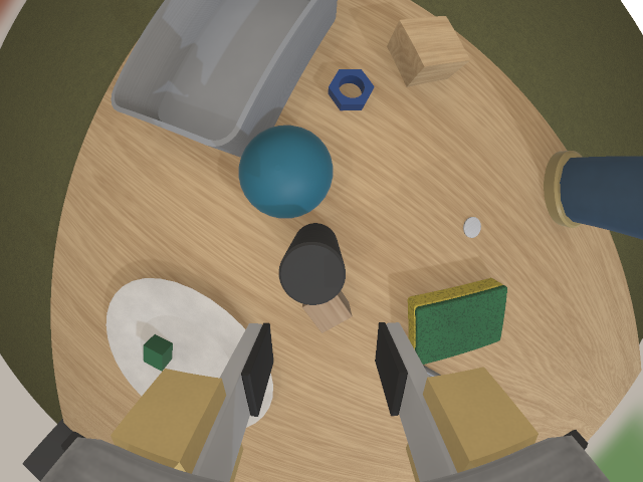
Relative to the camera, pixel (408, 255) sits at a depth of 22.5 cm.
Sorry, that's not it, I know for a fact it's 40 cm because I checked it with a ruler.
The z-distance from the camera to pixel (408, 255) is 40 cm.
